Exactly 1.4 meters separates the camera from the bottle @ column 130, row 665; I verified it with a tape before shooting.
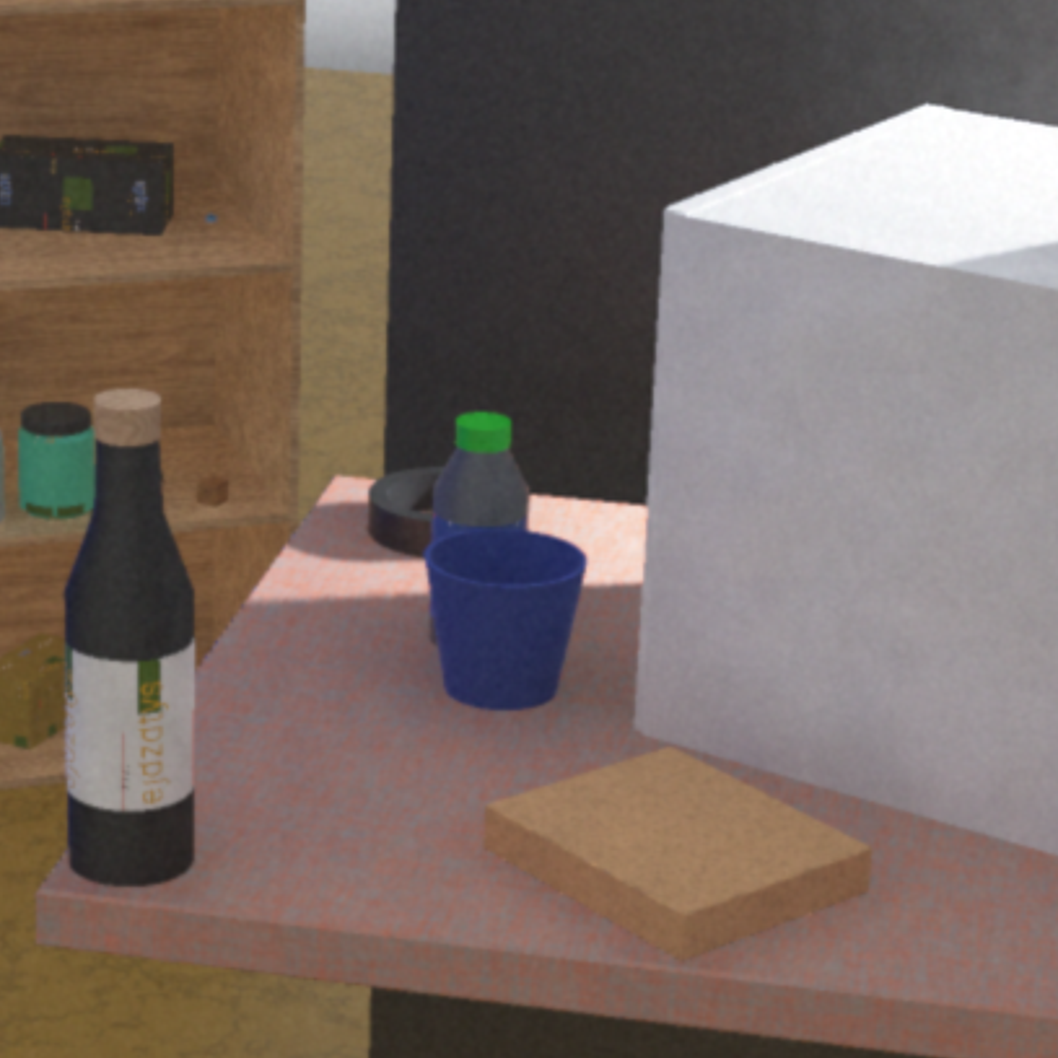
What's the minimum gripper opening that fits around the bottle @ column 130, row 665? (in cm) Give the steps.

Depth ≈ 140.0 cm (given)
Edge pixels: (66, 637), (193, 637)
Size in the image = 193 - 66 = 127 px
Focal length ≈ 3240 px
True size = depth * size in the image / focal length = 140.0 * 127 / 3240 = 5.5 cm
